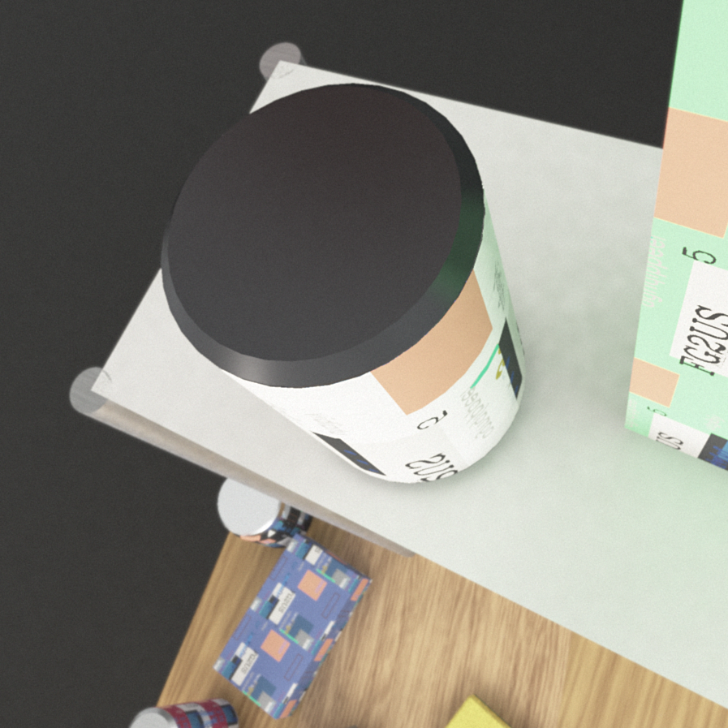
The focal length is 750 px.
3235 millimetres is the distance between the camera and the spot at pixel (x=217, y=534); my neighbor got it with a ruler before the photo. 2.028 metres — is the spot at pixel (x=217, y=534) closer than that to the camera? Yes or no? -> No
